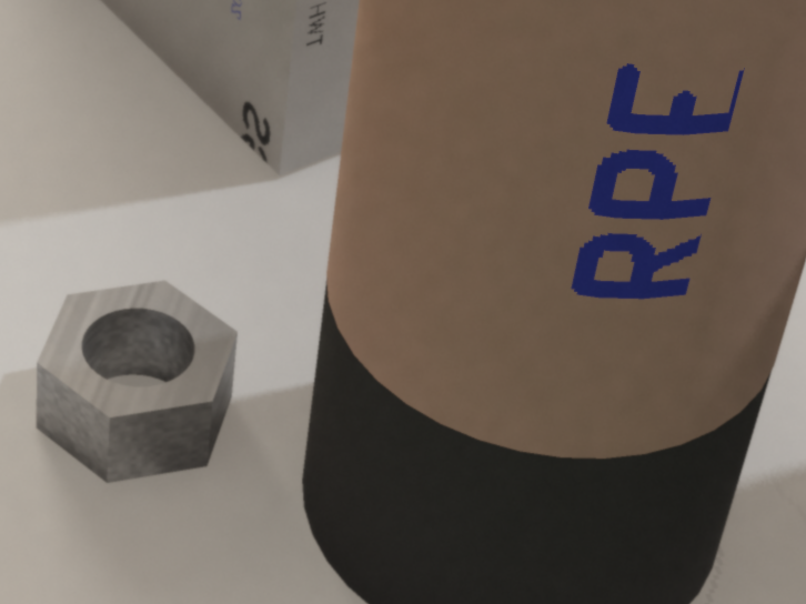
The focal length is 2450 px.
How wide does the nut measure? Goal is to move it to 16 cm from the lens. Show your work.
Depth ≈ 34.7 cm
Endpoints: (36, 379), (232, 383)
Apparent span = √((232 − 36)² + (383 − 379)²) = 196 px
Real span = depth × apparent span / focal length = 34.7 × 196 / 2450 = 2.8 cm
